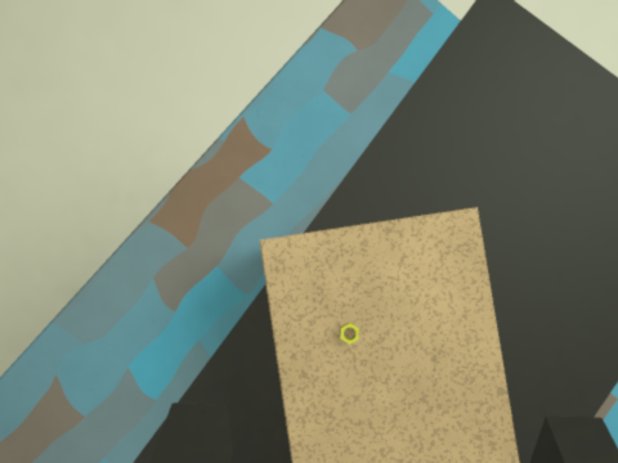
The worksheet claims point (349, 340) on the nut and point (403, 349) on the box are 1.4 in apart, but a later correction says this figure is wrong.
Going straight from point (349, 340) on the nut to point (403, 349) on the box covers 1.2 in.
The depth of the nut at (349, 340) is 10.6 in.
